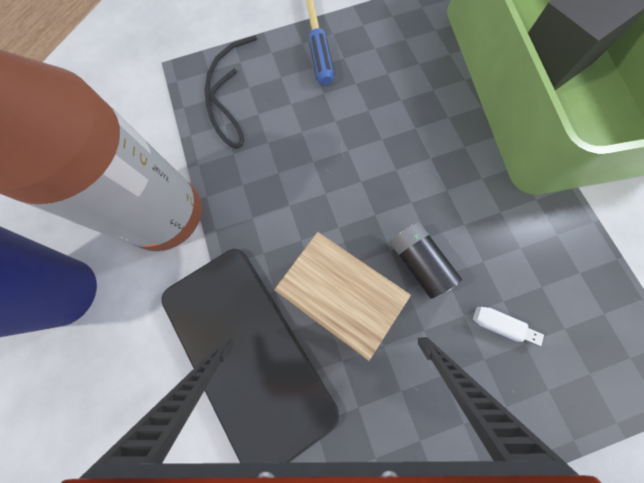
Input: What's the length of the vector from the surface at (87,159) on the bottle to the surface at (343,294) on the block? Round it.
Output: Straight line: 6 in.
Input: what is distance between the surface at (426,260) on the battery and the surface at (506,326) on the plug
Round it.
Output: Somewhere around 3 in.
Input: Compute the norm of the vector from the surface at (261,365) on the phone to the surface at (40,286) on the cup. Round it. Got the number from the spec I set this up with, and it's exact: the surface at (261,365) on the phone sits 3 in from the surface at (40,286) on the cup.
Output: From what you told me, 3 in.
